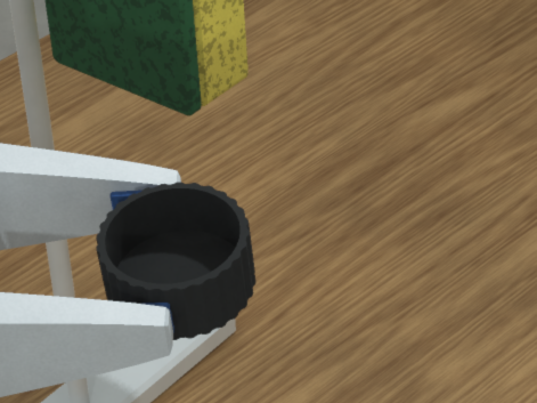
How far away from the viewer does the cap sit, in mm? I'd say 442 millimeters.
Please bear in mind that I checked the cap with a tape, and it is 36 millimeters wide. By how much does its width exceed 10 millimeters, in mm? It works out to 26 millimeters.
